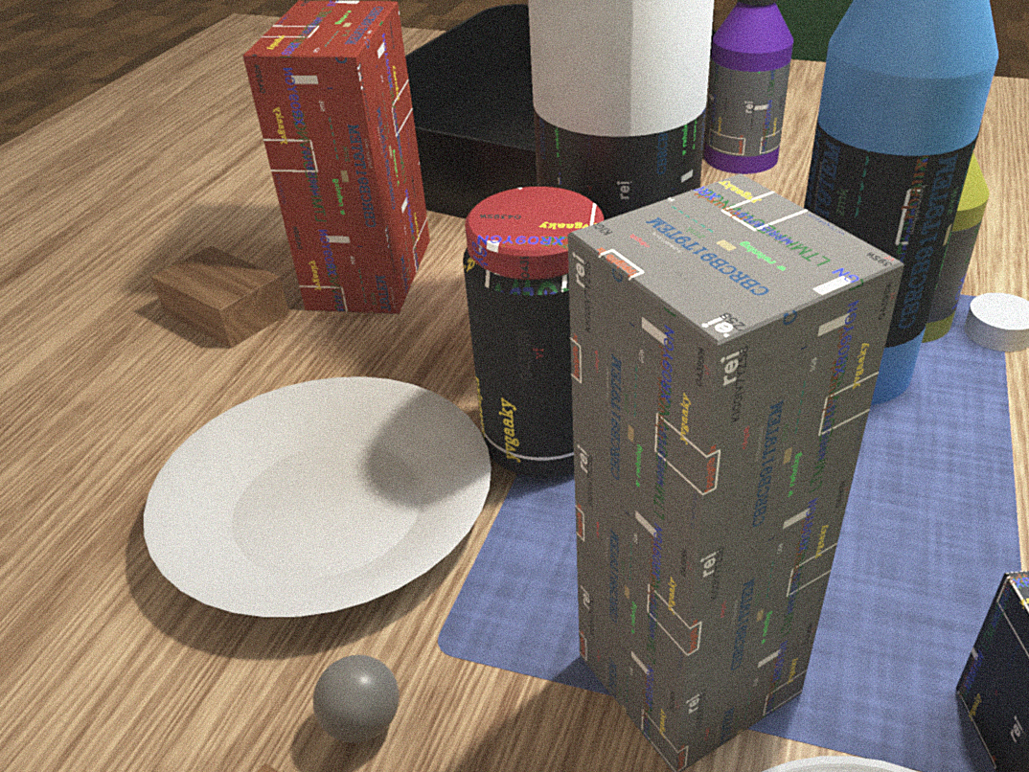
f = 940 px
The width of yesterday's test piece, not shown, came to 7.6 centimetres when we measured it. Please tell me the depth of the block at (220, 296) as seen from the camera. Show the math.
Actual span ≈ 5.5 cm
Opposite edges: (201, 332), (238, 258)
Span in the image = √((238 − 201)² + (332 − 258)²) = 83 px
Depth = focal length × actual span / span in the image = 940 × 5.5 / 83 = 62.3 cm
